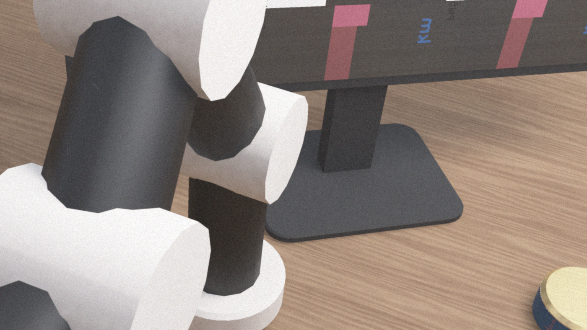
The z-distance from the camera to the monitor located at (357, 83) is 30.3 inches.
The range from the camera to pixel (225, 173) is 22.3 inches.
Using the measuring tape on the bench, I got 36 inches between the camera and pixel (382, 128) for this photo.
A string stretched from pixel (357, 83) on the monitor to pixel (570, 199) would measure 11.4 inches.
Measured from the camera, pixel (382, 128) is 36 inches away.
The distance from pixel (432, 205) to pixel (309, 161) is 5.6 inches.
